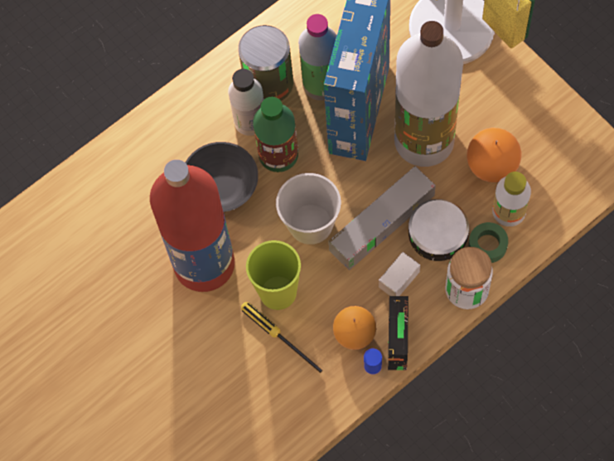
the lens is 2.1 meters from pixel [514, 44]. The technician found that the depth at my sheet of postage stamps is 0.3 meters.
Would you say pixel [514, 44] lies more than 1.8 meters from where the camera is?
yes
